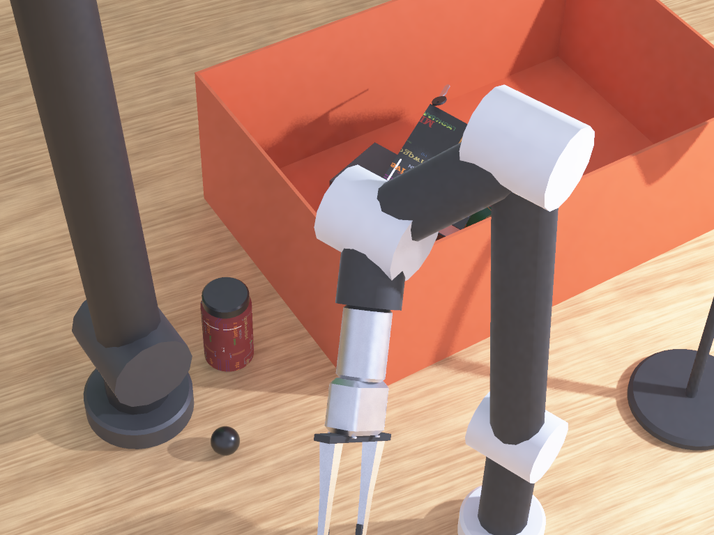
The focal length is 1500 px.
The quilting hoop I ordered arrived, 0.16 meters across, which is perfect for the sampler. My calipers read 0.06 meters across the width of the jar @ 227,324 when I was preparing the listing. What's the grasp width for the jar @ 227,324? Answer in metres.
0.06 meters
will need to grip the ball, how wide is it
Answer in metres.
0.03 meters
